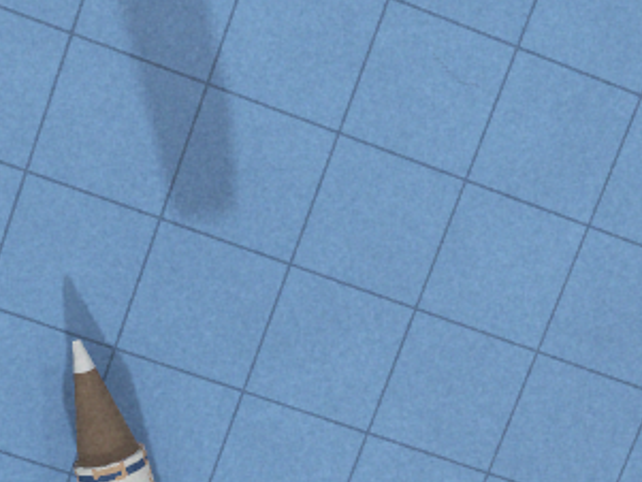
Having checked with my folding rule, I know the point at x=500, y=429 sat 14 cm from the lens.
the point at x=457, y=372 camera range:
13.8 cm.
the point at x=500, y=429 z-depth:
14 cm.
